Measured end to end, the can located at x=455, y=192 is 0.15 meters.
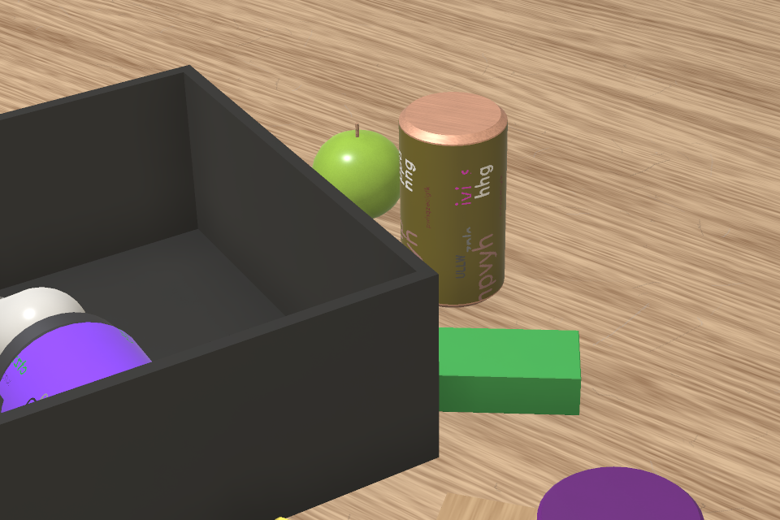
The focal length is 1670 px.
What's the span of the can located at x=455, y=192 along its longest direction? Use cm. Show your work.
Real size ≈ 15.0 cm (from the question)
So the length is 15.0 cm.
